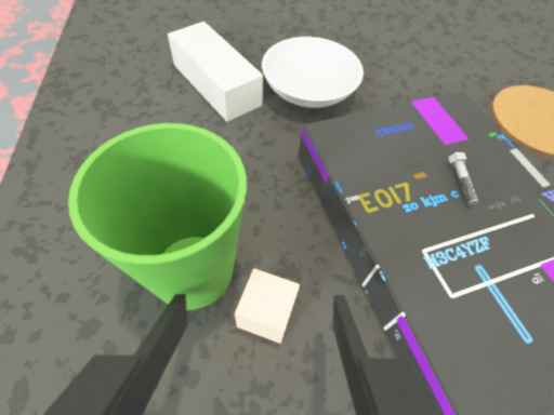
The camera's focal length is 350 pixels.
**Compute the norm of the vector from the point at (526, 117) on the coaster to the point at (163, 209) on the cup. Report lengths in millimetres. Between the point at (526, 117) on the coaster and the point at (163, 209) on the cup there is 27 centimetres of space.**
270 mm

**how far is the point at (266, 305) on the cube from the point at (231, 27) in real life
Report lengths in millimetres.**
262 mm

